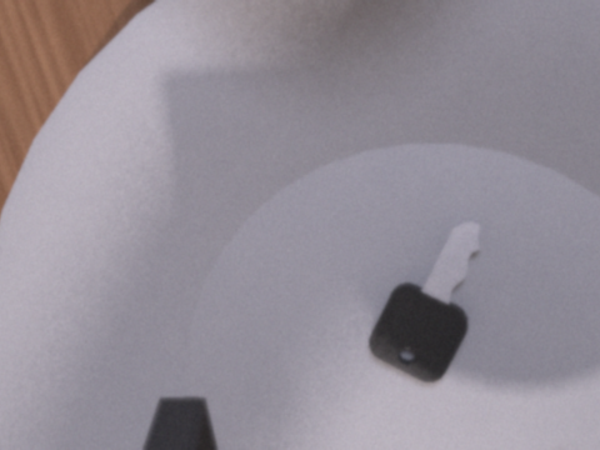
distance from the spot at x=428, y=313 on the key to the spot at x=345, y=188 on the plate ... 3 cm.
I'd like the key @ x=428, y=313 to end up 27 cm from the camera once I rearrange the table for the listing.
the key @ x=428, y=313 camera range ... 14 cm.
